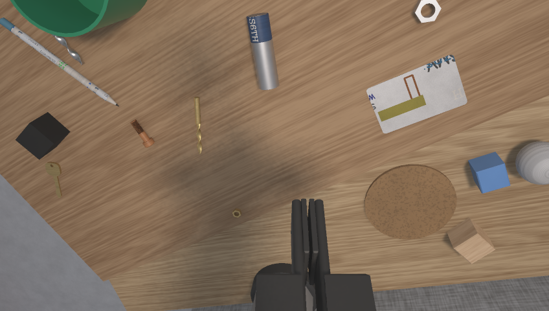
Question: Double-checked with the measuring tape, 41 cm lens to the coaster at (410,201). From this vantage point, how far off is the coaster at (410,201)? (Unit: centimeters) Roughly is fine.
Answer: The stated value is 41 cm.

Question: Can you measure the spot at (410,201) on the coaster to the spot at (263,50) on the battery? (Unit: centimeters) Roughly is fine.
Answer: It comes to 21 cm.

